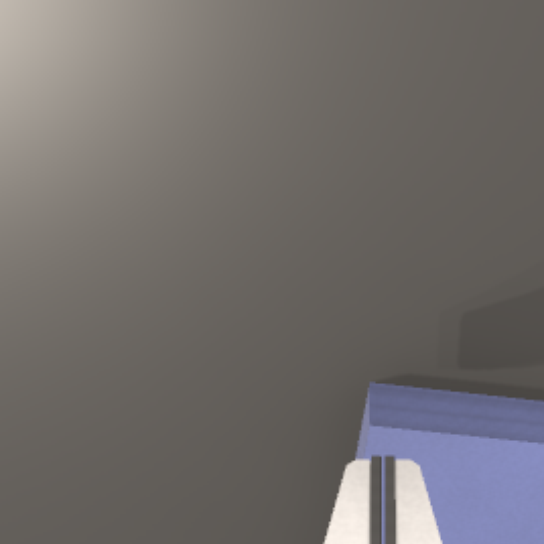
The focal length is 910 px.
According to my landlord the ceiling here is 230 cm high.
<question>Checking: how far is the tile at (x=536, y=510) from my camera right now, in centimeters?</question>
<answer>About 14 cm</answer>
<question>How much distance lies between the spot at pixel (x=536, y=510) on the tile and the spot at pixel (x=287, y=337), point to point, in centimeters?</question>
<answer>About 5 cm</answer>
